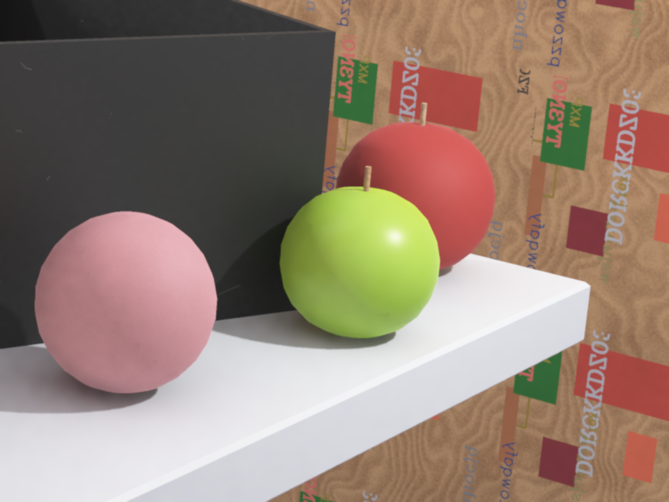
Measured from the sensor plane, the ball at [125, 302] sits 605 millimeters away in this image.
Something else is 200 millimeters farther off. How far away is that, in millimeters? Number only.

805

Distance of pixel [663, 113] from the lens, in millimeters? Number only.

1087

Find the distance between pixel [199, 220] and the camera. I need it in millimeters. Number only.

698

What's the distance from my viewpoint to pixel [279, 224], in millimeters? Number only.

718

